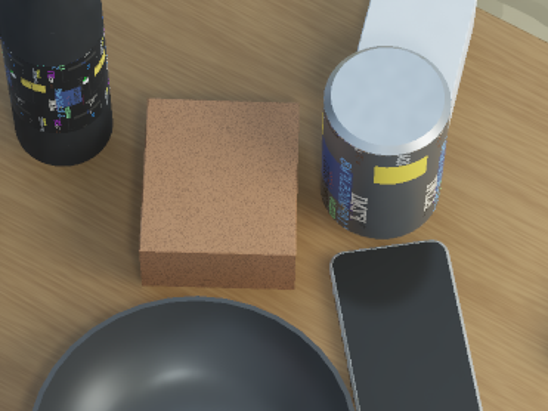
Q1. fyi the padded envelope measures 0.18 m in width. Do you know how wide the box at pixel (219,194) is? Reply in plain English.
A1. Close to 0.09 m.

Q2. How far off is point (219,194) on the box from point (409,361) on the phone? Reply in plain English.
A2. My estimate is 0.15 m.

